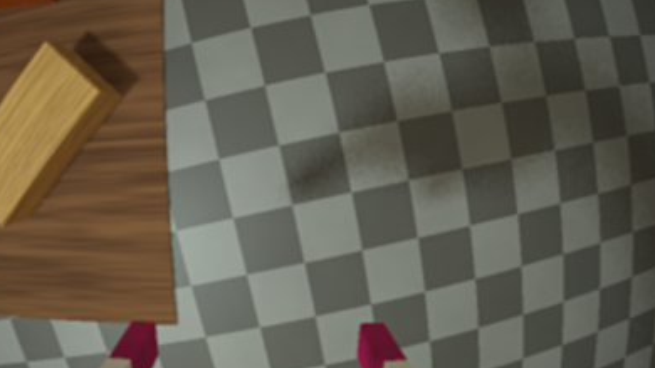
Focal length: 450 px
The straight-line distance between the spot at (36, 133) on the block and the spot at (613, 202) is 43.4cm.
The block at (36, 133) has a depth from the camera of 23.4cm.
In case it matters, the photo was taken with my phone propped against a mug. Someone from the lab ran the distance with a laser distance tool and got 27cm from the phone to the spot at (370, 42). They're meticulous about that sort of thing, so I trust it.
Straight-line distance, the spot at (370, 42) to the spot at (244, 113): 9cm.
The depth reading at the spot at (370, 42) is 27cm.
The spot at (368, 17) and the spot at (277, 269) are 16.9cm apart.
